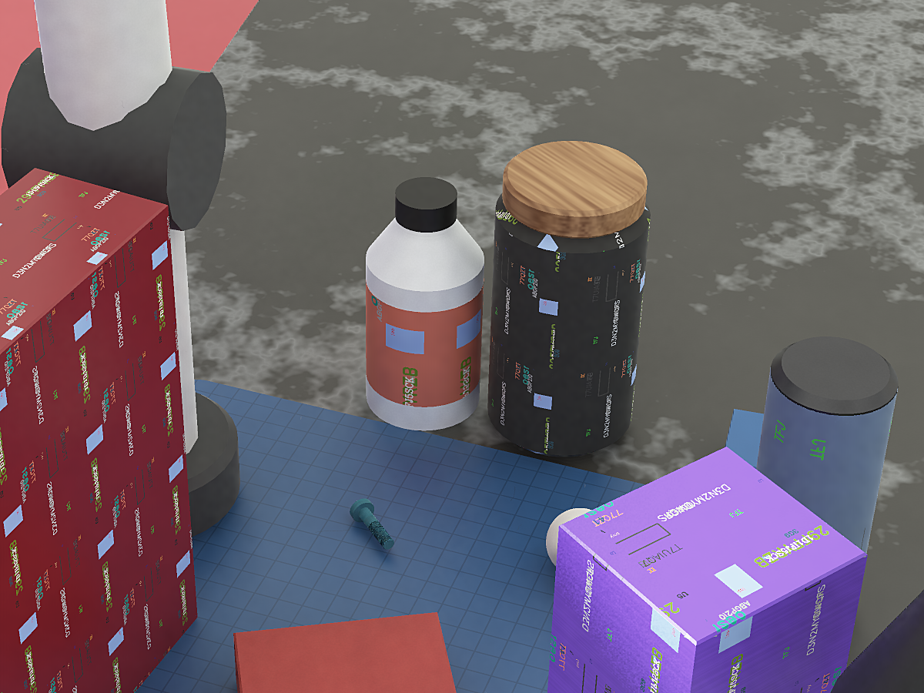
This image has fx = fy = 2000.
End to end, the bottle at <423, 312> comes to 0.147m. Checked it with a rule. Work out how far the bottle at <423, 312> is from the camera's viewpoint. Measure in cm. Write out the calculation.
Real size ≈ 14.7 cm, as given
Edges: (425, 177), (425, 430)
Size in the image = 430 - 177 = 253 px
Depth = focal length · real size / size in the image = 2000 · 14.7 / 253 = 116.2 cm
